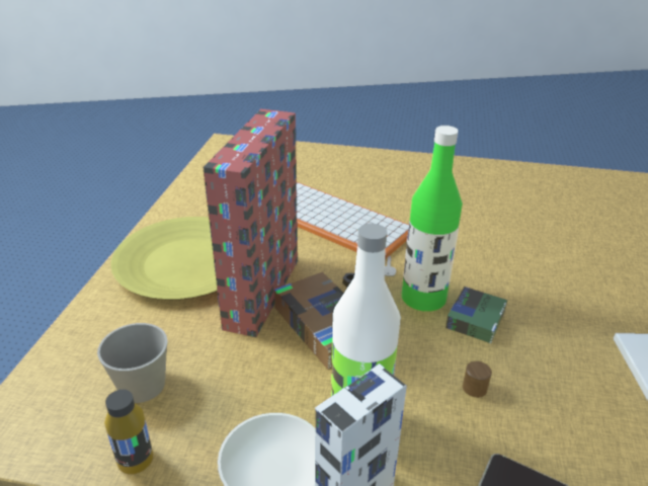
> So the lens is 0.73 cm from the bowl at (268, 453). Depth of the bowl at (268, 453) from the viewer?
Roughly 0.726 metres. The 0.73 cm figure must have the wrong number or unit.
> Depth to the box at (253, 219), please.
around 0.801 metres
